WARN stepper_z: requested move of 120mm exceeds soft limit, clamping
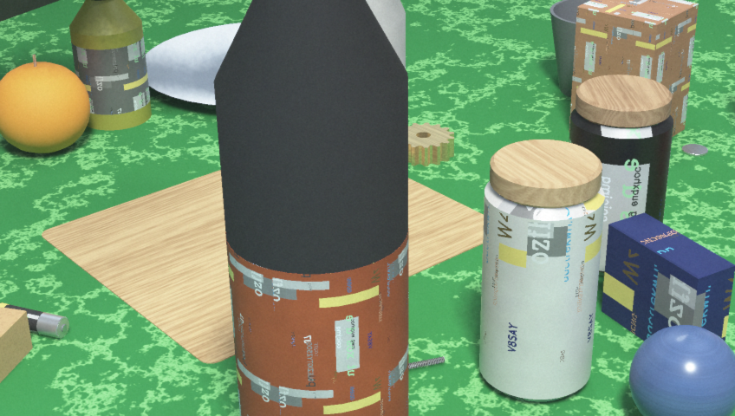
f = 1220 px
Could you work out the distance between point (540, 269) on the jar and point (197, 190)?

around 386mm

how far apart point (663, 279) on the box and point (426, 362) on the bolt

around 153mm

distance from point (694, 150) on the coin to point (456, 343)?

around 358mm

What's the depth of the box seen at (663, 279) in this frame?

around 742mm

